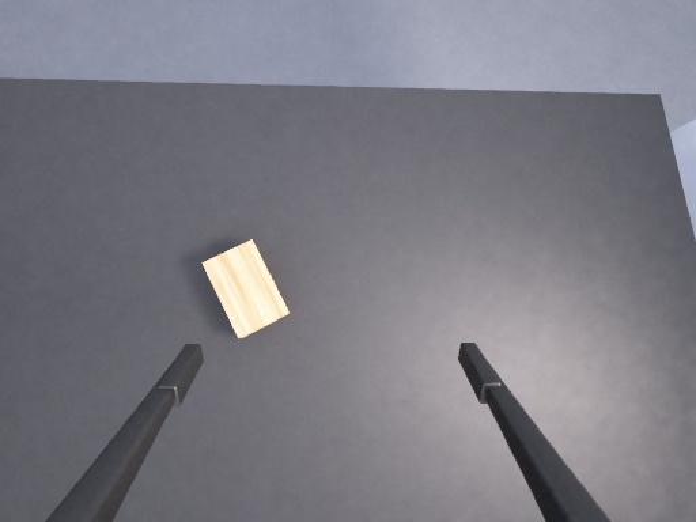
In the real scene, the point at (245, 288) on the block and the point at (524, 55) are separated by 1384 millimeters, point to point.
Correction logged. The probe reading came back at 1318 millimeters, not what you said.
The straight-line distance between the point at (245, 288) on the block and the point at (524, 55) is 1318 millimeters.
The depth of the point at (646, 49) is 1227 millimeters.
